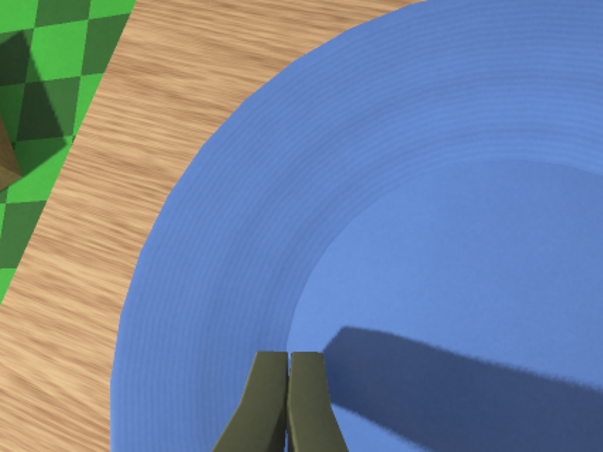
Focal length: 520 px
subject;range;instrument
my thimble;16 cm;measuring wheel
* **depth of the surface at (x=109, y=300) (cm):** 19
